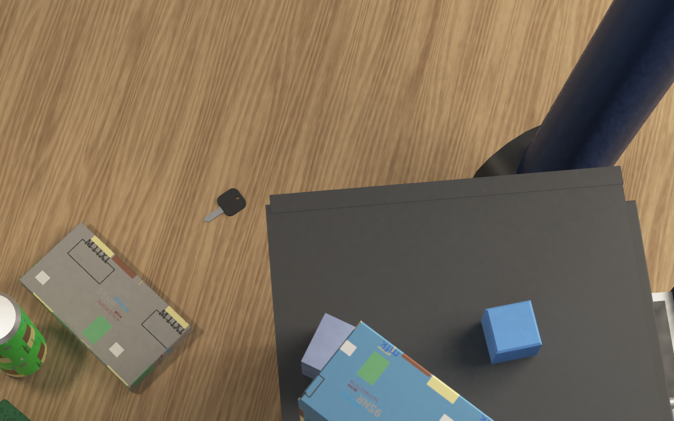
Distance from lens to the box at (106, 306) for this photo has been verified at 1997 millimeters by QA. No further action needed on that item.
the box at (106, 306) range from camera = 1997 millimeters.
